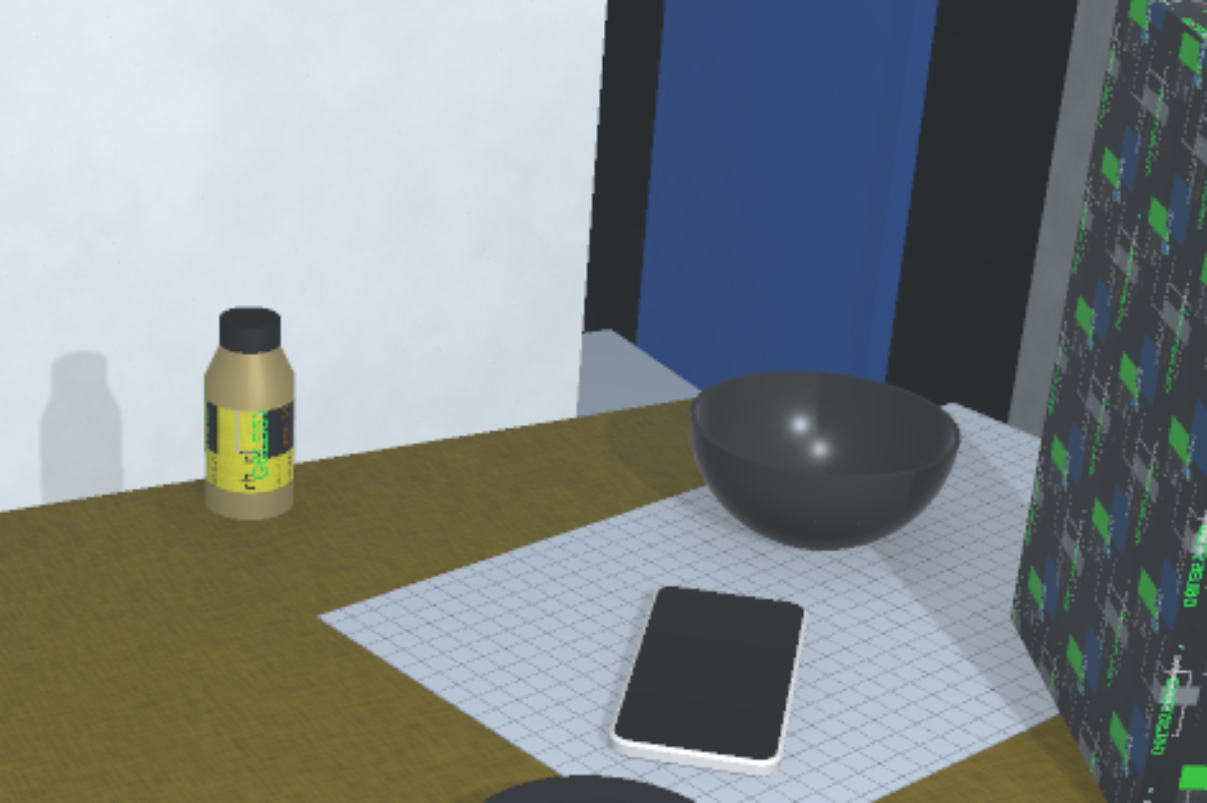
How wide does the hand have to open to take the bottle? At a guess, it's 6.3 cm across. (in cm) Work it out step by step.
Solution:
Distance: about 116.7 cm
Opposite edges: (205, 412), (294, 412)
Span in the image = 294 - 205 = 89 px
Focal length: about 2380 px
Real span = distance * span in the image / focal length = 116.7 * 89 / 2380 = 4.4 cm
